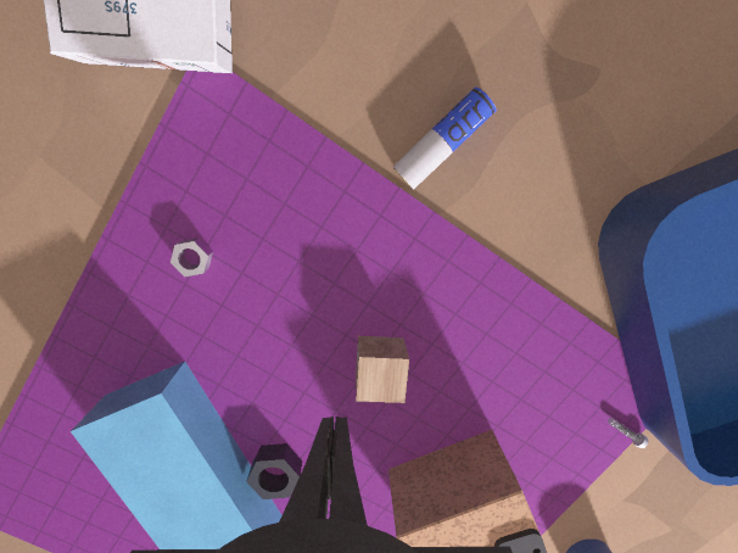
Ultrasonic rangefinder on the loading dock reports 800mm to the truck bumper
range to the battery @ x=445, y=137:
196mm
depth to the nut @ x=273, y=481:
253mm
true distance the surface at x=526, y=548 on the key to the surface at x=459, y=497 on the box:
39mm
